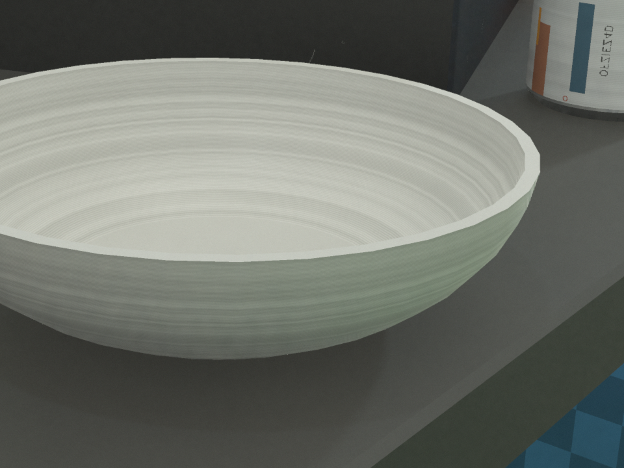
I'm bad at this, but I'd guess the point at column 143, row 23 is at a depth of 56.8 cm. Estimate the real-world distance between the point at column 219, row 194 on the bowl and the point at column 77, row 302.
10.2 cm

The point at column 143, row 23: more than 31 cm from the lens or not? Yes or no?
yes

